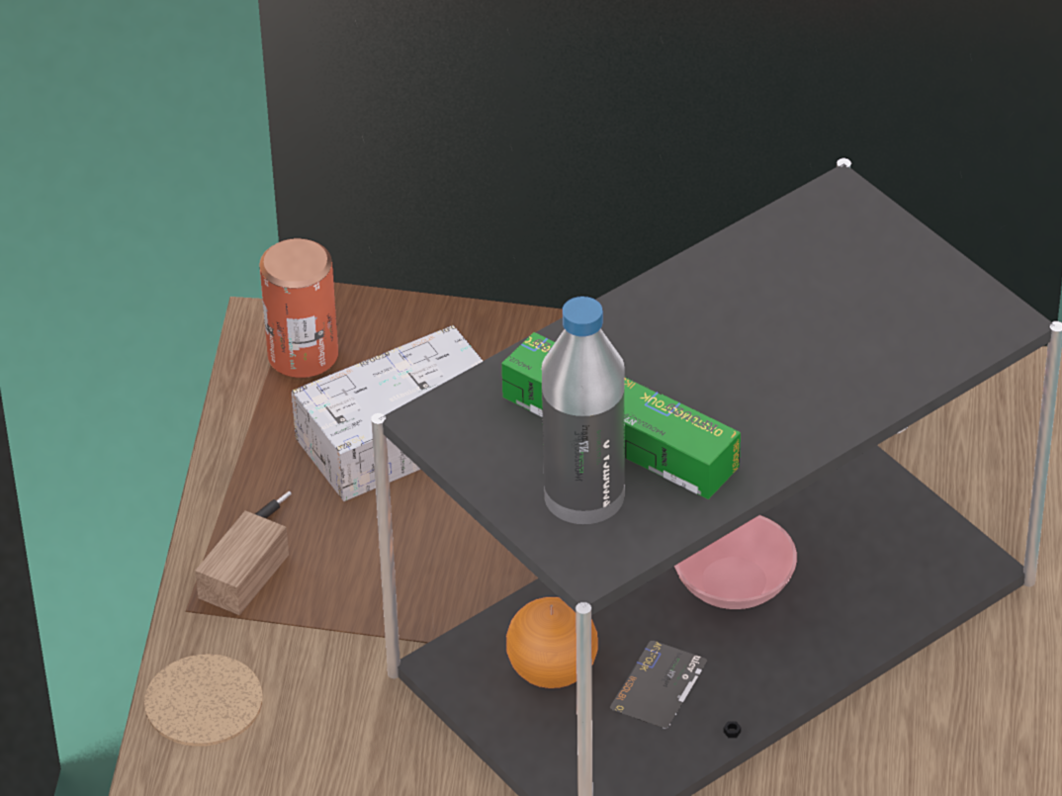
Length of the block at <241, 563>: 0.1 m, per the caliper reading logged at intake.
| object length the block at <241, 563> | 0.1 m |
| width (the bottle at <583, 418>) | 0.07 m |
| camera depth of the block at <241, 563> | 3.59 m |
